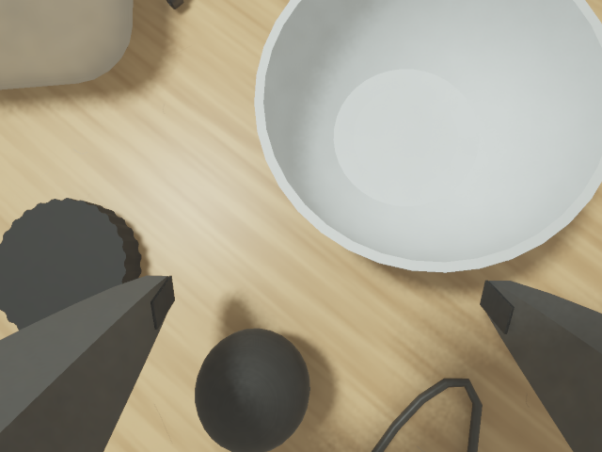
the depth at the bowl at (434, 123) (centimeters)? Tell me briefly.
Close to 14.6 centimetres.

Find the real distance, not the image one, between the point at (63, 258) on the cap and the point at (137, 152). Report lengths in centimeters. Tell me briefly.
Around 5.4 centimetres.

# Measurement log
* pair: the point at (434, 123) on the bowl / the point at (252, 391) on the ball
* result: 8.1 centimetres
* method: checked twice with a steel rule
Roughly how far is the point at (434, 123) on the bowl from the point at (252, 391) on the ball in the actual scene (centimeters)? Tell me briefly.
It's 8.1 centimetres, as stated.

